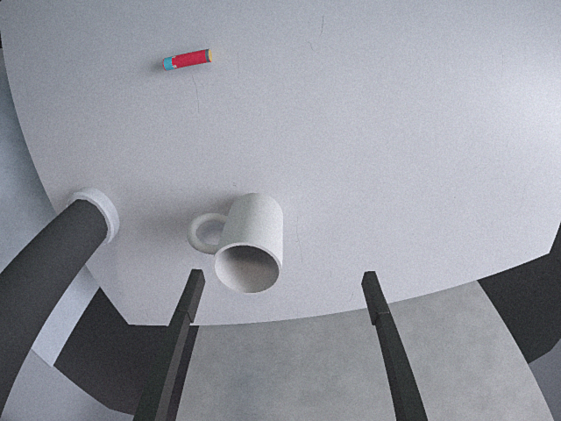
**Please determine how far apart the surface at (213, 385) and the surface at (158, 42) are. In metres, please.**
0.755 m

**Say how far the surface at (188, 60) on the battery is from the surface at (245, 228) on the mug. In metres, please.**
0.176 m

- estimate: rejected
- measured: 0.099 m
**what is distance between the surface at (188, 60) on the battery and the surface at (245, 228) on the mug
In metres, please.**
0.099 m

